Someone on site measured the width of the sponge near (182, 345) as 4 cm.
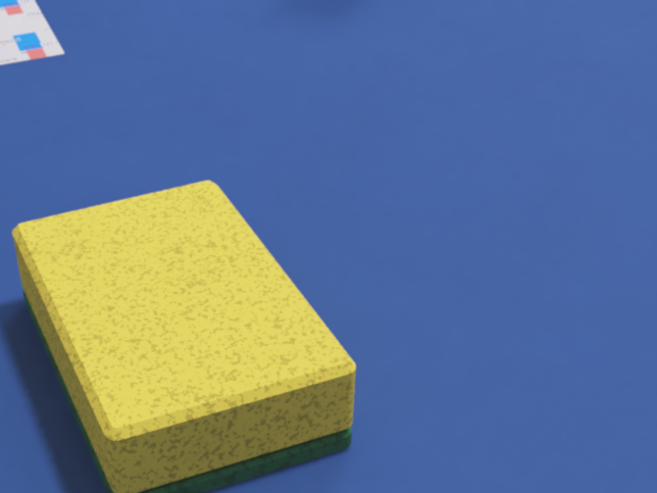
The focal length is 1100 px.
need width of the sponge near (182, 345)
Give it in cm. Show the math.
Physical span ≈ 4.0 cm (from the question)
Answer: 4.0 cm
